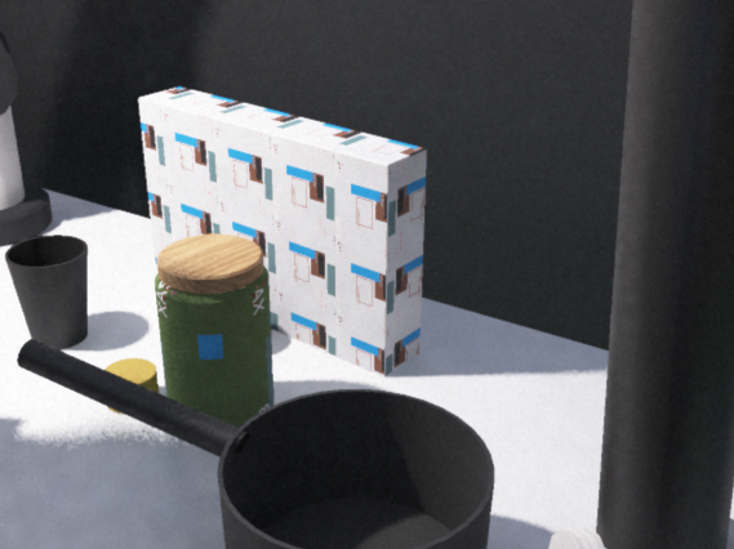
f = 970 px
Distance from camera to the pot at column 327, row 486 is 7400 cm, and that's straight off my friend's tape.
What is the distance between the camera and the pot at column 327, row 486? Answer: That 7400 cm doesn't fit this picture. I'd estimate 70 cm.
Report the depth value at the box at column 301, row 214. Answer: 86 cm
